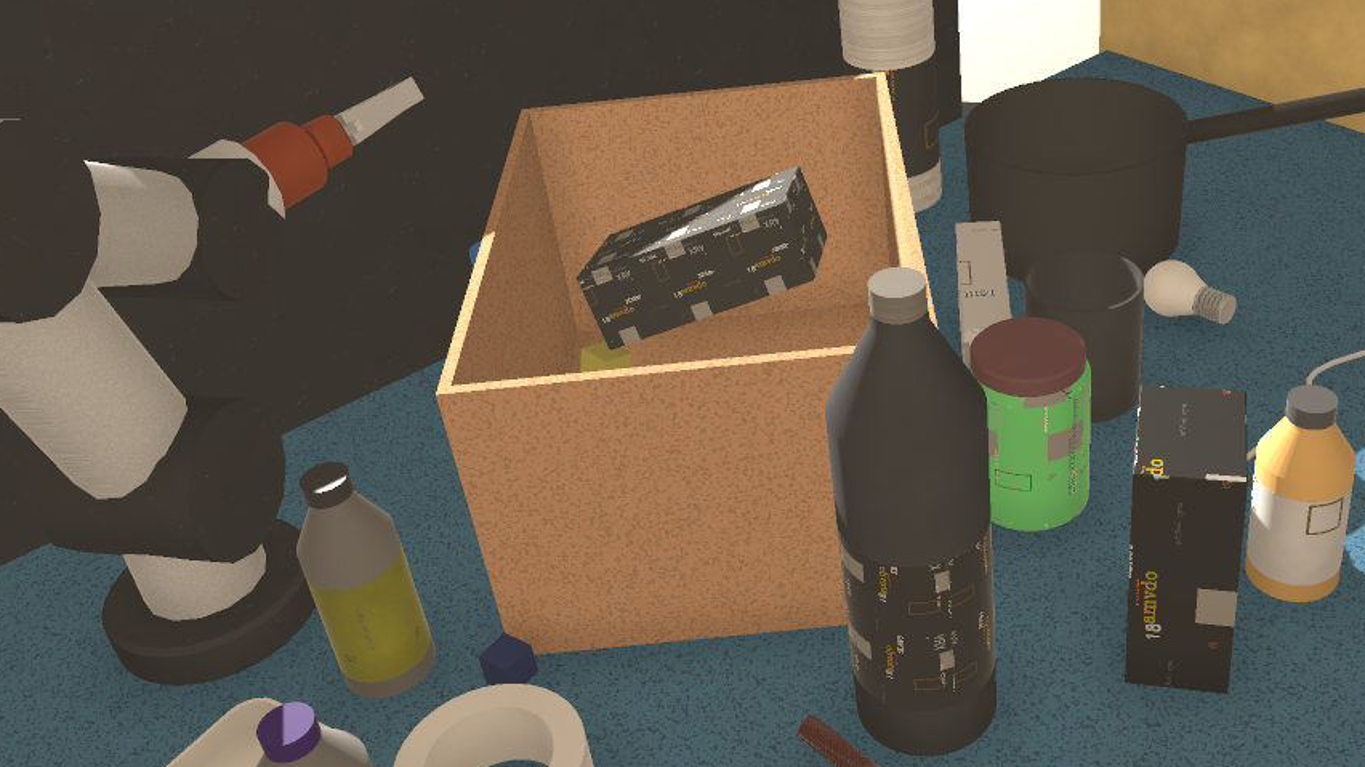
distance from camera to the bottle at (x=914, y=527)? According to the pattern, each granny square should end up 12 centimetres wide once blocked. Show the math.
Actual size ≈ 8.3 cm
Edge pixels: (836, 514), (989, 509)
Size in pixels = √((989 - 836)² + (514 - 509)²) = 153 px
Focal length ≈ 1450 px
Depth = focal length × actual size / size in pixels = 1450 × 8.3 / 153 = 78.7 cm
